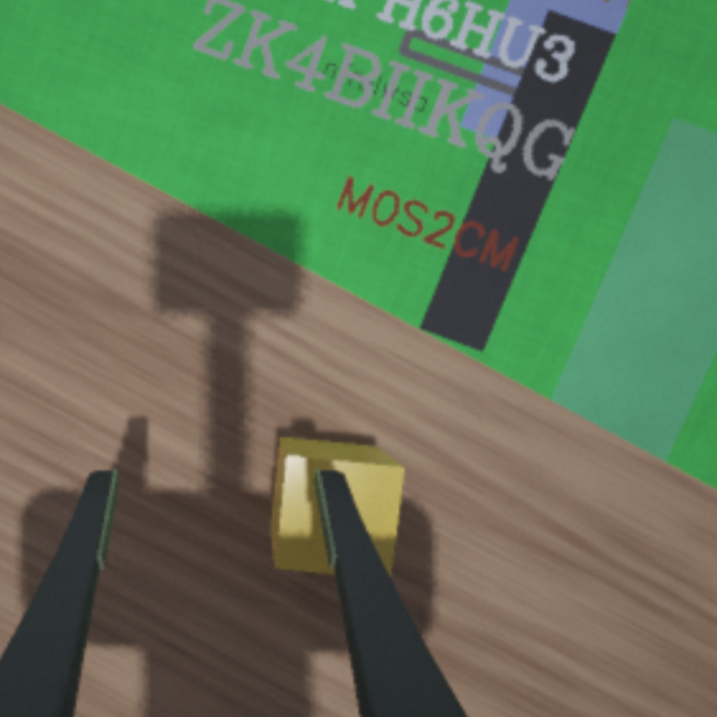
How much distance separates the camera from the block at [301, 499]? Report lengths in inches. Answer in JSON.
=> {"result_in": 6}
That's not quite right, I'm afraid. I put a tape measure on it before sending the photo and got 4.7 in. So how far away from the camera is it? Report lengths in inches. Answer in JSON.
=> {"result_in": 4.7}
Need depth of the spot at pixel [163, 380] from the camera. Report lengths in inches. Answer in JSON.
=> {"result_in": 5.4}
